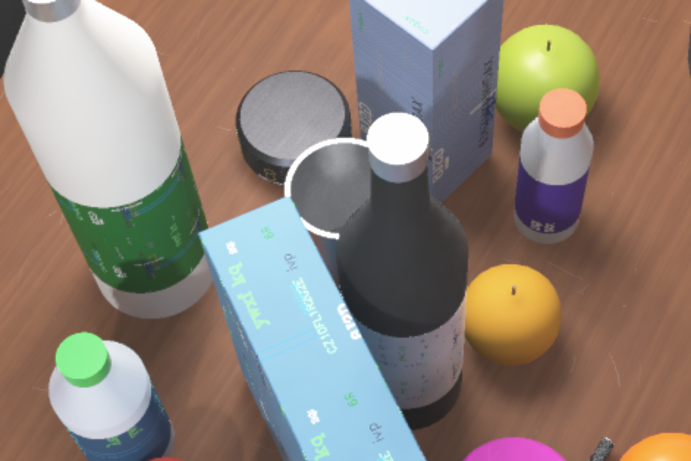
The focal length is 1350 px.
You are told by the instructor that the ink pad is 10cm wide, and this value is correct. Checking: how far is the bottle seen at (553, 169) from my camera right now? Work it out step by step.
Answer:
True size ~ 4.6 cm
Opposite edges: (519, 159), (587, 172)
Size in the image = sqrt((587 - 519)**2 + (172 - 159)**2) = 69 px
Distance = focal length * true size / size in the image = 1350 * 4.6 / 69 = 90.0 cm
